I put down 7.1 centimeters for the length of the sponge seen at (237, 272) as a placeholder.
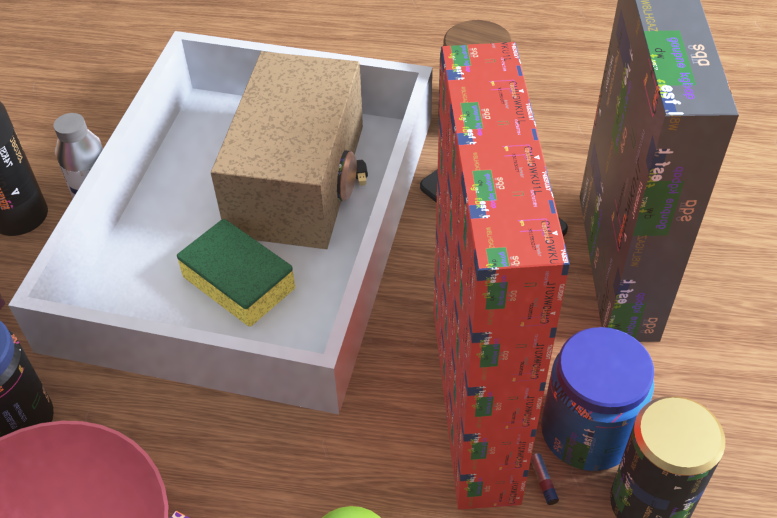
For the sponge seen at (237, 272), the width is 7 centimeters.
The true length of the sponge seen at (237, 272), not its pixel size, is 10.4 centimeters.
